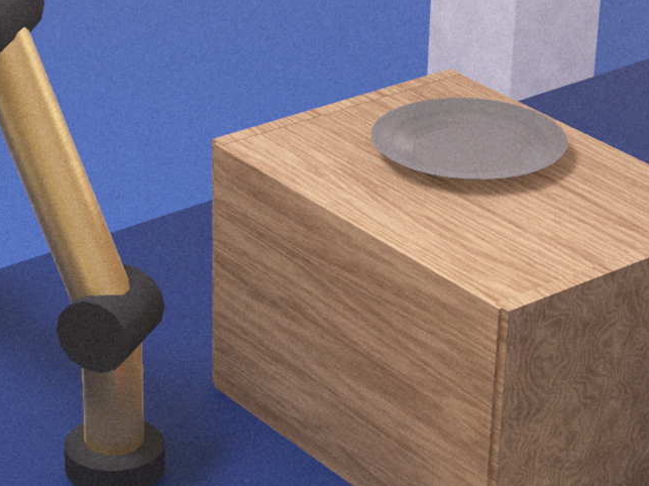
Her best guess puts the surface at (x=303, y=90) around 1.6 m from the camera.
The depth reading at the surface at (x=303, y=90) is 4.6 m.
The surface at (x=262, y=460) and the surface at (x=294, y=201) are 0.3 m apart.
